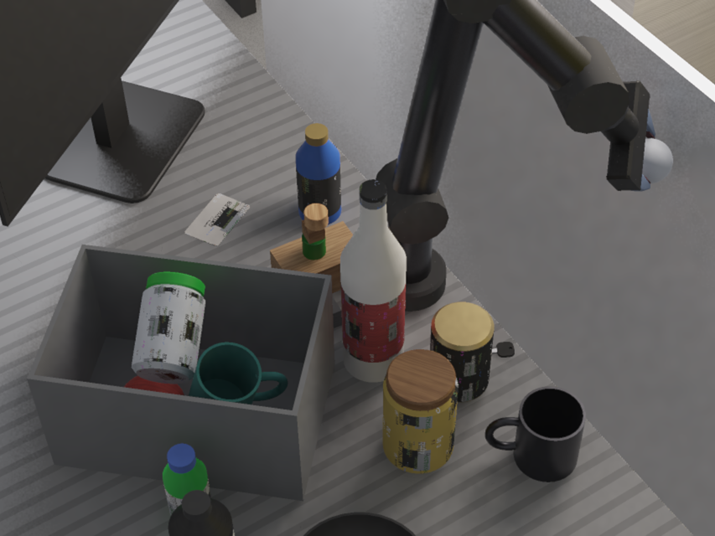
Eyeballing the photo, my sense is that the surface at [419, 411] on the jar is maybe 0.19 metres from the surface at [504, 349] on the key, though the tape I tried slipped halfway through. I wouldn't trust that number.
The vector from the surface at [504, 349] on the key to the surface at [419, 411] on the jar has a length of 0.24 metres.
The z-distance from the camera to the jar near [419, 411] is 1.51 metres.
